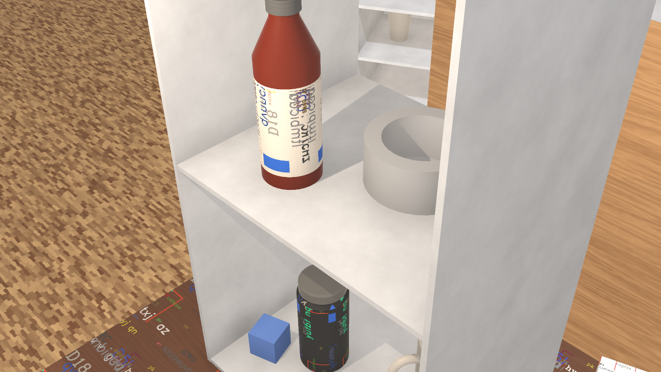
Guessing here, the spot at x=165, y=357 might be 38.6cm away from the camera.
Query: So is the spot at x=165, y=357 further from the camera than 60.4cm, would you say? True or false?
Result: true
